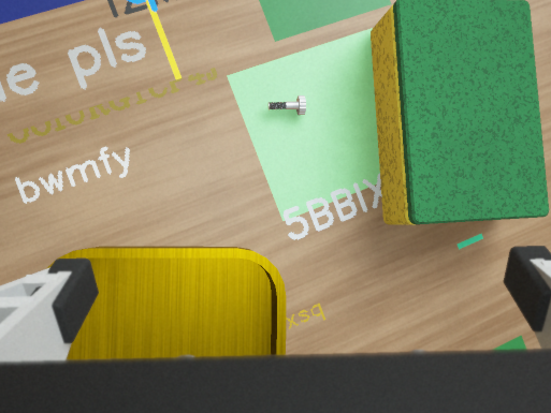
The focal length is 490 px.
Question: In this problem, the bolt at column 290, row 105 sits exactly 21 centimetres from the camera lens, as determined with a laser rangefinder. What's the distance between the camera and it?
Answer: 21 centimetres

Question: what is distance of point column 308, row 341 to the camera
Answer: 21.3 centimetres

